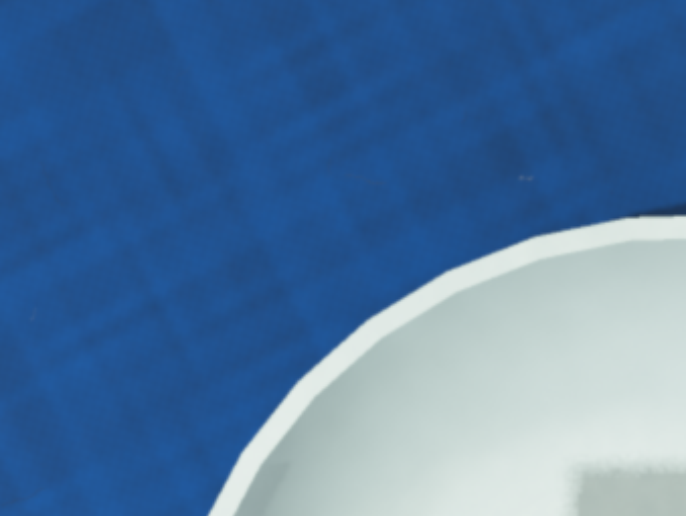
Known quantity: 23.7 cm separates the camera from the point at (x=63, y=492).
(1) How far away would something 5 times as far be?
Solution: 118.5 cm
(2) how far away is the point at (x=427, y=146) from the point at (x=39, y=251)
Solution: approx. 9.5 cm
